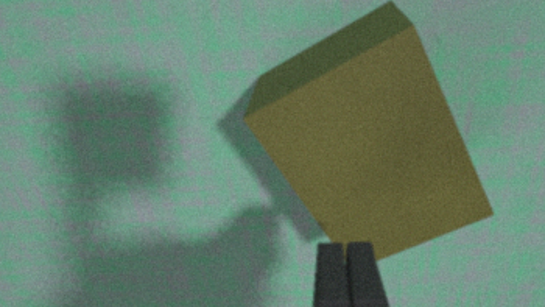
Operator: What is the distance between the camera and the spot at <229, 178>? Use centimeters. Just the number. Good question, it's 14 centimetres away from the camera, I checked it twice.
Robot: 14
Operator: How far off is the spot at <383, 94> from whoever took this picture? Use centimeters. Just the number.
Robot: 8.8
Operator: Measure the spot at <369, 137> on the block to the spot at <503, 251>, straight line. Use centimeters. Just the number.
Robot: 9.2
